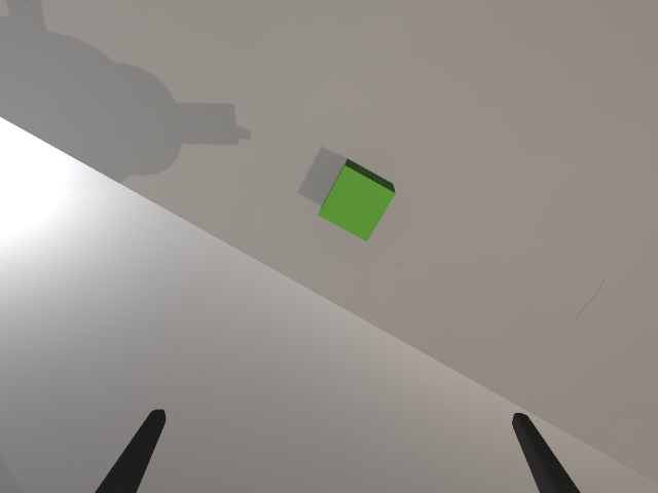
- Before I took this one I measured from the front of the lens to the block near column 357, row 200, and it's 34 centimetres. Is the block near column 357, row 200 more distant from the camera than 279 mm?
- Yes
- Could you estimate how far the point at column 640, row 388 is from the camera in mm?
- 408 mm
